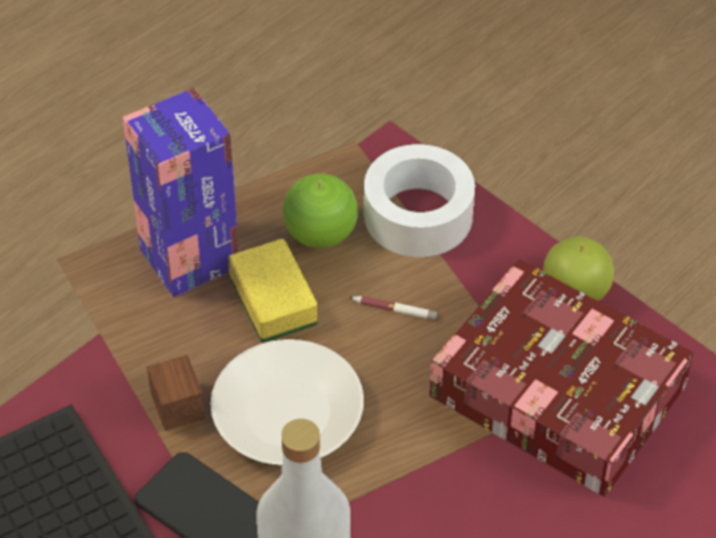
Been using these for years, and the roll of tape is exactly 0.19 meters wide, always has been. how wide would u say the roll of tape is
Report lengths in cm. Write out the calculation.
Real size ~ 19.0 cm, as given
No estimate is needed, so the answer is 19.0 cm.
